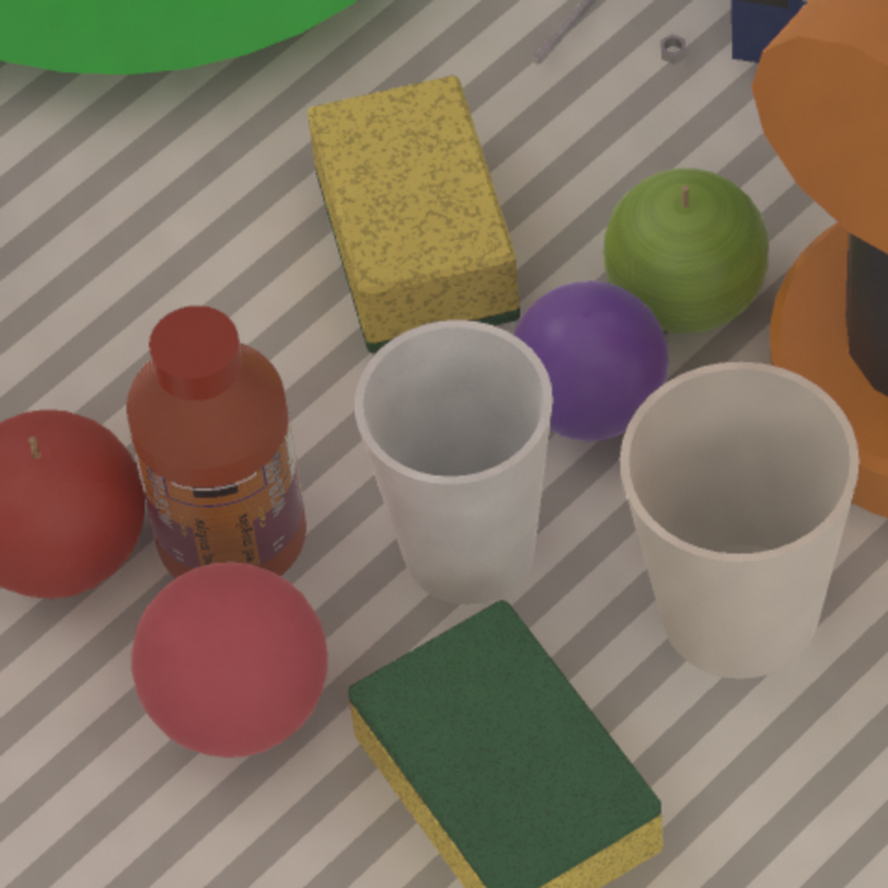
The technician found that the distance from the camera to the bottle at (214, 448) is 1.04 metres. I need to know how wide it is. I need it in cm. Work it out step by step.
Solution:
Depth = 104.0 cm (from the question)
Edge pixels: (135, 457), (291, 431)
Size in the image = √((291 - 135)² + (457 - 431)²) = 158 px
Focal length ≈ 4170 px
Physical size = depth · size in the image / focal length = 104.0 · 158 / 4170 = 3.9 cm
